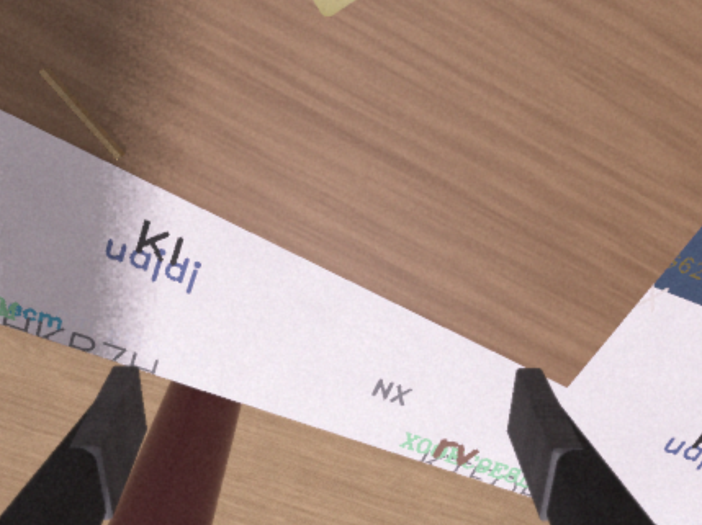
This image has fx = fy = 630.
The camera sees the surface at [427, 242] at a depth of 27.8cm.
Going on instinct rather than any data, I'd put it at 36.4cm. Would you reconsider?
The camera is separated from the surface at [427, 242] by 27.8cm.
